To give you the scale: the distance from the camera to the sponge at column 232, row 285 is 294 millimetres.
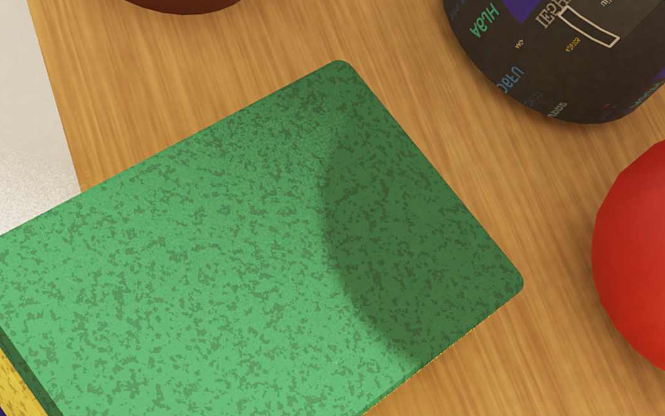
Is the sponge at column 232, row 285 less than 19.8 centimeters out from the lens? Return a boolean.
false
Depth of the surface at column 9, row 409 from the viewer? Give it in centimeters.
28.6 centimeters
